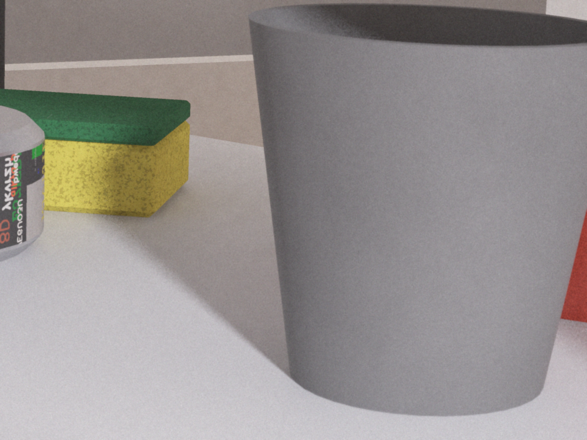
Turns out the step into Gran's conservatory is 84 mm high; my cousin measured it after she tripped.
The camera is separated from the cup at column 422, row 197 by 362 mm.
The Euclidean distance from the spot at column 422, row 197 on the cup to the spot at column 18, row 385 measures 97 mm.
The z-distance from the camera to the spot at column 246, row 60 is 907 mm.
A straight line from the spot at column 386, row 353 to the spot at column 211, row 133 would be 534 mm long.
